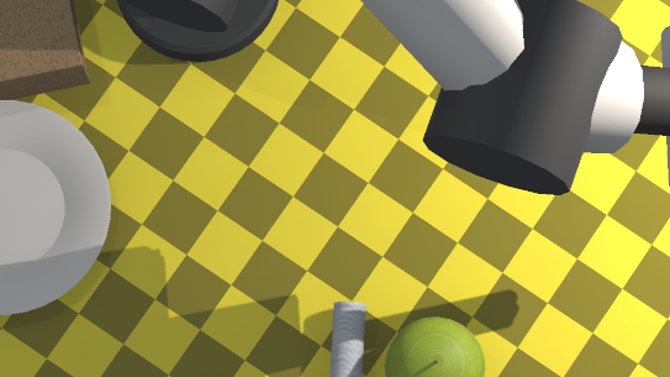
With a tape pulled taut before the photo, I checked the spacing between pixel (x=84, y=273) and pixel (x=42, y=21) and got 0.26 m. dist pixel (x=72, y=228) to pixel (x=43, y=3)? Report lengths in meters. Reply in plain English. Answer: It comes to 0.23 m.
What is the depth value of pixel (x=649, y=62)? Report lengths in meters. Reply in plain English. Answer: 2.8 m.
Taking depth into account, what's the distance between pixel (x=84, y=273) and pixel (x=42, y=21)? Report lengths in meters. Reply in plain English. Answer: It comes to 0.26 m.
